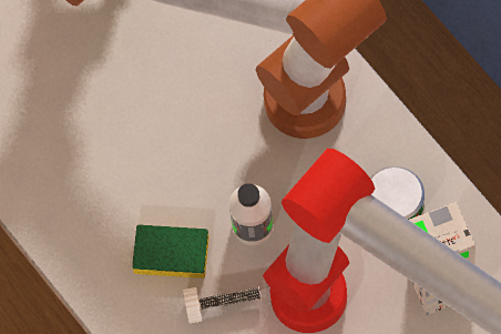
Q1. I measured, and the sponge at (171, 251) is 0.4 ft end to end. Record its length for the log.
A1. 0.4 ft.

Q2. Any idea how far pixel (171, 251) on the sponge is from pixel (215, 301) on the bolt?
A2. Around 0.4 ft.

